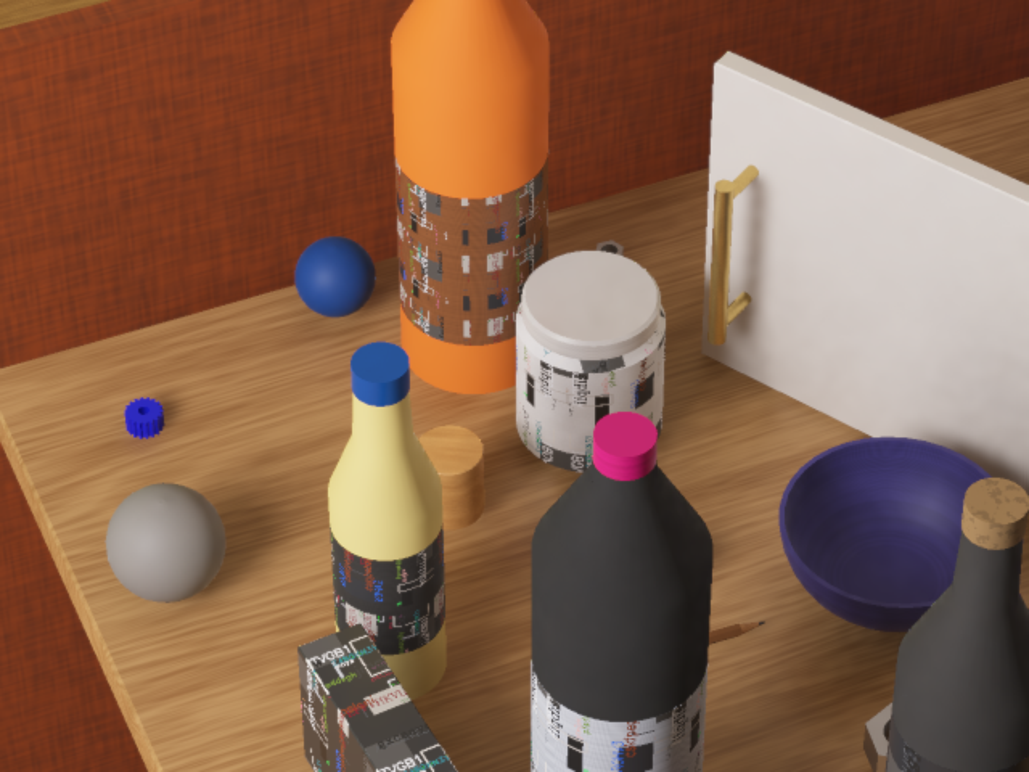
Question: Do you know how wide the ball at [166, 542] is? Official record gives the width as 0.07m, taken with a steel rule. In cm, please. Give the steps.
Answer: Real size = 7.0 cm (given)
There's nothing to calculate: the width is 7.0 cm.
